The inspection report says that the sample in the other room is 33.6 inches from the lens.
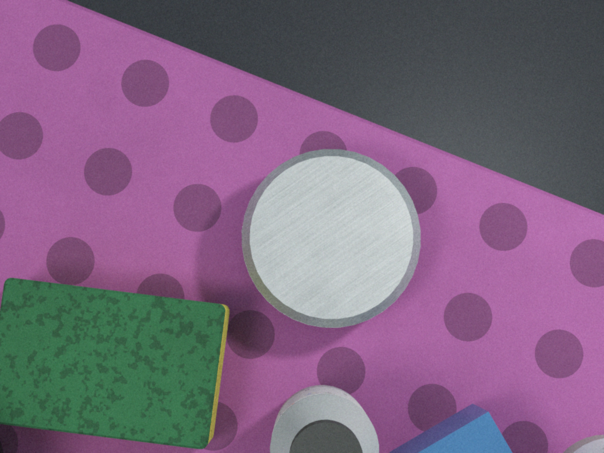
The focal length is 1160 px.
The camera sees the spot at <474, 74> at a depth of 54.6 inches.
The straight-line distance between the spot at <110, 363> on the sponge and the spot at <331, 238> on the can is 4.6 inches.
